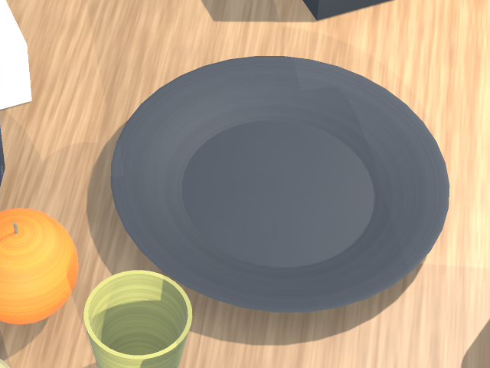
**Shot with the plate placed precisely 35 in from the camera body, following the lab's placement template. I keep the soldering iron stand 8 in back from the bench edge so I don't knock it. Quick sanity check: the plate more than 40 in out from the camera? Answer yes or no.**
no

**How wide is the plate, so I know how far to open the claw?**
8 in

